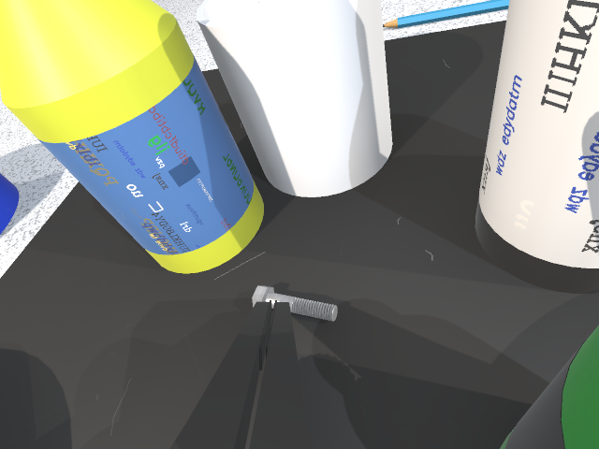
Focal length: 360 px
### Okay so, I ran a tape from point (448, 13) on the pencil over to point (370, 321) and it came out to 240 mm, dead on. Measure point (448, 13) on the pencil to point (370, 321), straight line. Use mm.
240

